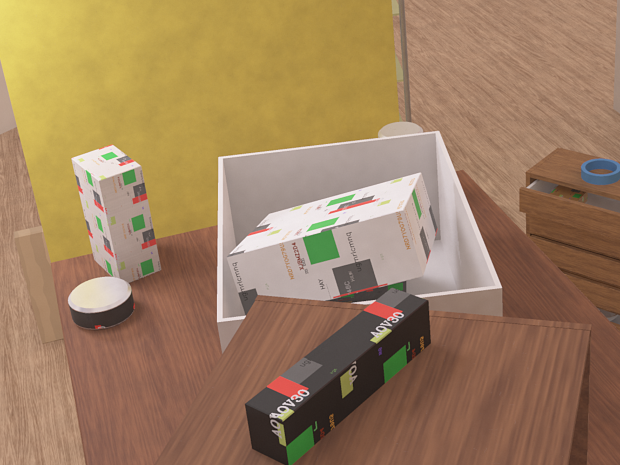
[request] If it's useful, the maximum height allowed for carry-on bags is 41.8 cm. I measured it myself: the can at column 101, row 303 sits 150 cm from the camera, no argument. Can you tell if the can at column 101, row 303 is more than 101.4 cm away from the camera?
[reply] yes
